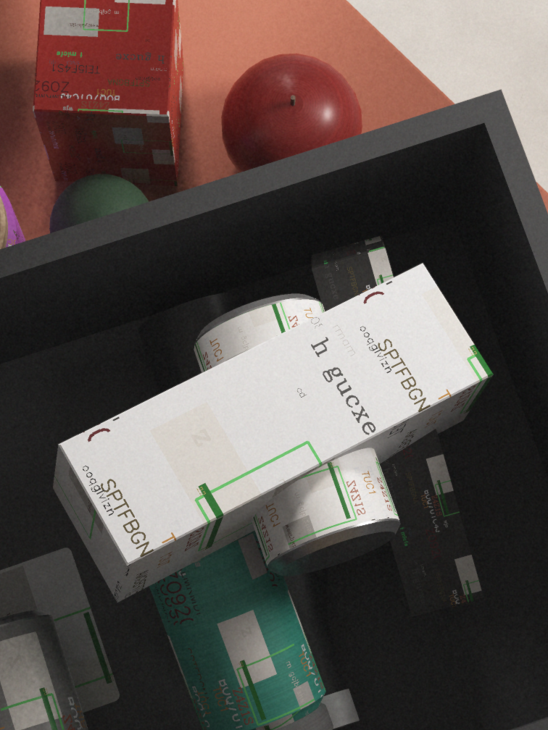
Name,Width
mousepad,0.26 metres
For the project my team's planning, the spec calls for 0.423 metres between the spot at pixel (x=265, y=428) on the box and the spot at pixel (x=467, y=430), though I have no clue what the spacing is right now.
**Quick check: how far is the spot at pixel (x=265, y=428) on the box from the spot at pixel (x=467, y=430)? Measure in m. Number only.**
0.207

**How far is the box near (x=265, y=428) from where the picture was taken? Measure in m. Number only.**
0.978

